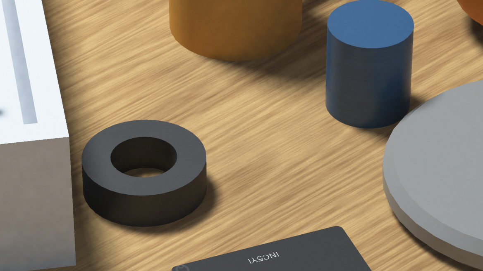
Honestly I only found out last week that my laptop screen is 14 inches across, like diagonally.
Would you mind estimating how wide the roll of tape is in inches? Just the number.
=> 2.3
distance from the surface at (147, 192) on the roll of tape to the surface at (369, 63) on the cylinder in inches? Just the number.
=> 5.2
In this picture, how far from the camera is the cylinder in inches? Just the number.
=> 47.7
